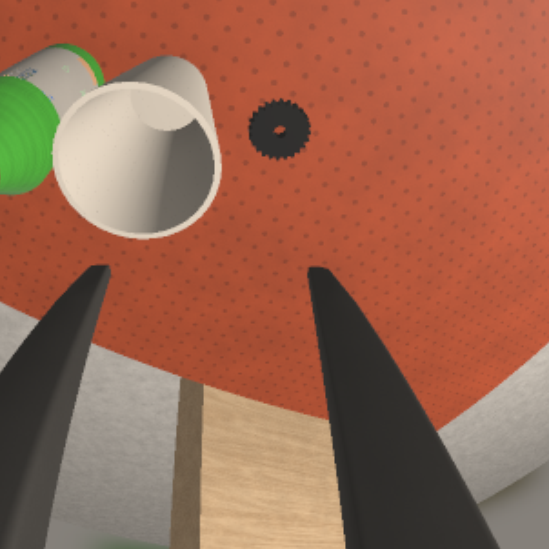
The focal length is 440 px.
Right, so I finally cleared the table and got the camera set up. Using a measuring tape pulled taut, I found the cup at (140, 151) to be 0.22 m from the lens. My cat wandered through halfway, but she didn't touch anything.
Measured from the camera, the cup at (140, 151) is 0.22 m away.
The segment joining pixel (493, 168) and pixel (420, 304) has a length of 0.134 m.
